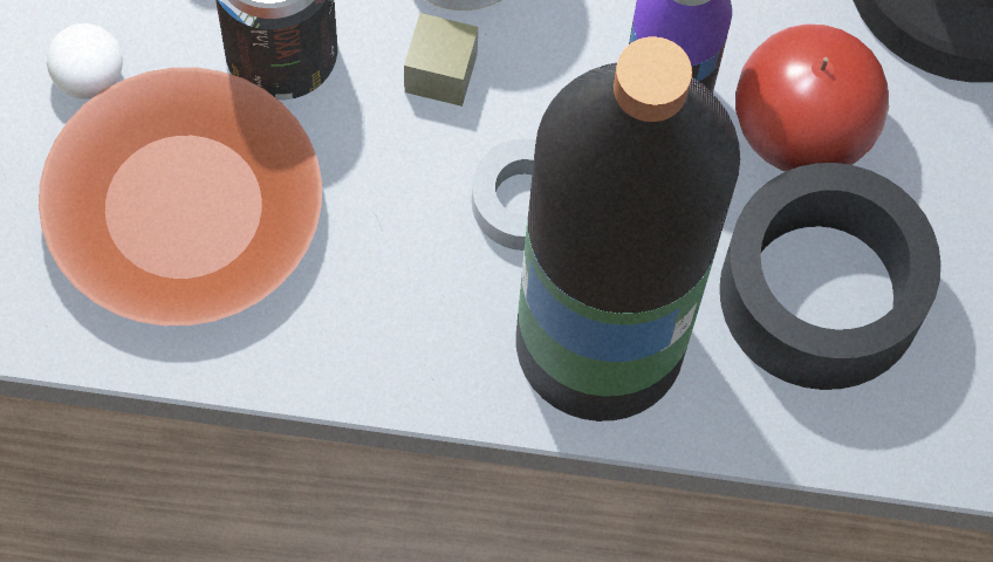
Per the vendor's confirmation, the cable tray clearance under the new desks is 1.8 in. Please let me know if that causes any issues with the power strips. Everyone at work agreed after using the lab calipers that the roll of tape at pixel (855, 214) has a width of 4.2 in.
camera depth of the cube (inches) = 50.6
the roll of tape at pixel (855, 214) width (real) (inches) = 4.2
